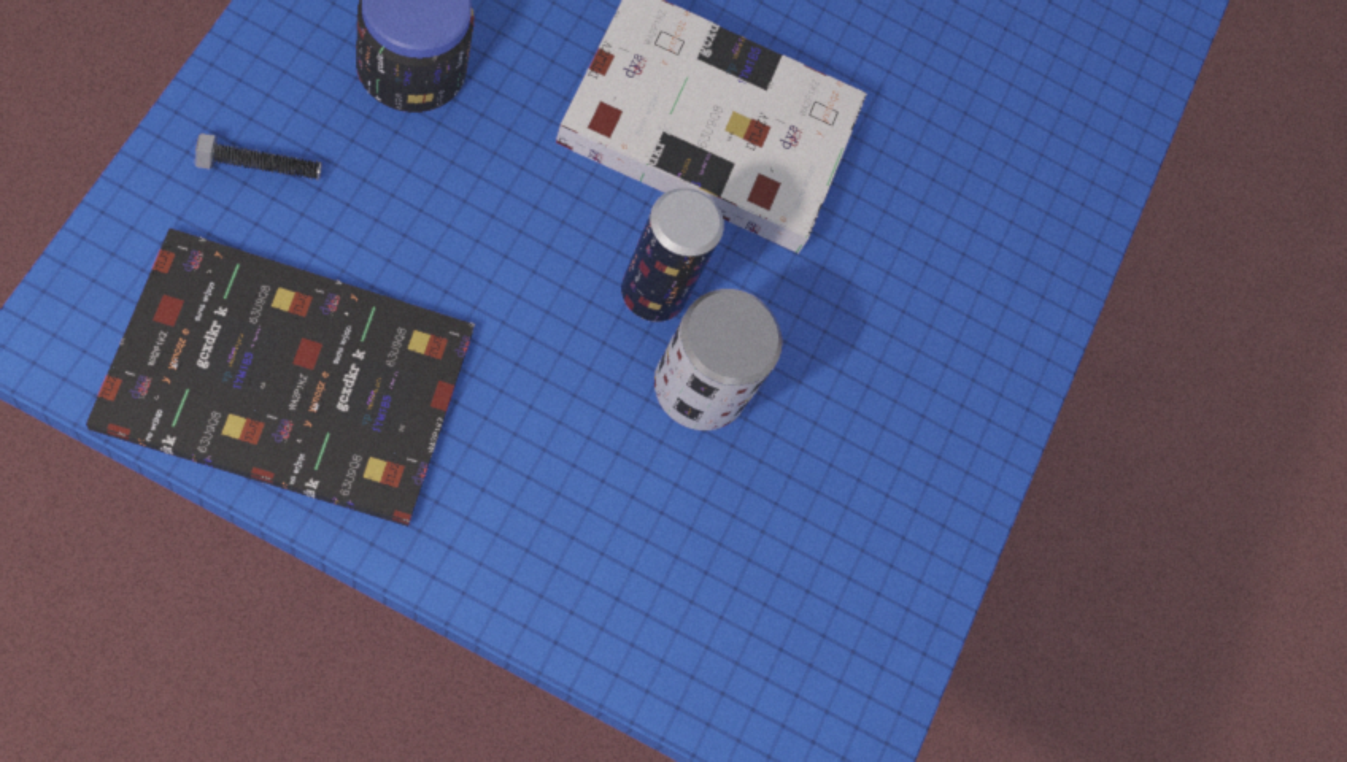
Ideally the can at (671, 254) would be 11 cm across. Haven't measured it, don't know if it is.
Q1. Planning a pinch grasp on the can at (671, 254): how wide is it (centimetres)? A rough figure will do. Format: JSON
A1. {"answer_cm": 5}

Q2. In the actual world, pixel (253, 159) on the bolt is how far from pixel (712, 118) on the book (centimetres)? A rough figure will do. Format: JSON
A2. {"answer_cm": 36}

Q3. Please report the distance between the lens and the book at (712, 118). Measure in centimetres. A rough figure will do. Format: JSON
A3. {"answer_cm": 130}

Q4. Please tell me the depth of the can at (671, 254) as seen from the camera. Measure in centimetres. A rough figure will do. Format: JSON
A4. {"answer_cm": 114}

